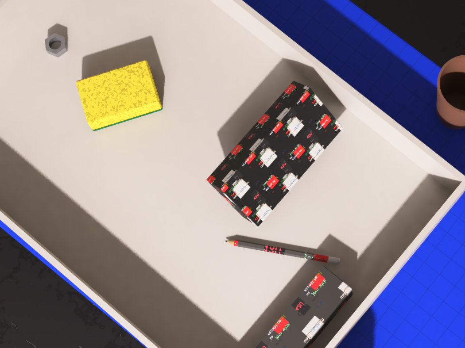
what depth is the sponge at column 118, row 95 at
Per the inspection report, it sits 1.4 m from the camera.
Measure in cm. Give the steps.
Distance from the camera ≈ 140.0 cm (from the question)
So the depth is 140.0 cm.
